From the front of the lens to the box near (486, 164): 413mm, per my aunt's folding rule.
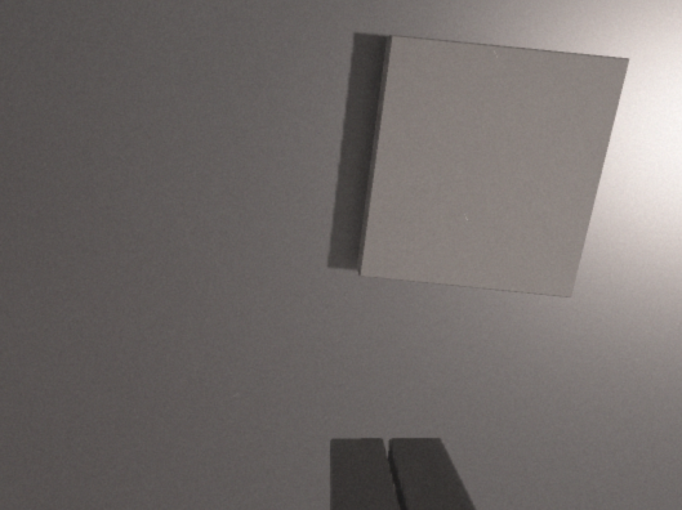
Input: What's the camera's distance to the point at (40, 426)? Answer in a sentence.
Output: Measured from the camera, the point at (40, 426) is 482mm away.
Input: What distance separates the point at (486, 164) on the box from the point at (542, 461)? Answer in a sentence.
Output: Measured in 3D, the distance from the point at (486, 164) on the box to the point at (542, 461) is 249mm.
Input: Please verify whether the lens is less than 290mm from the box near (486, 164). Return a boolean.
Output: False
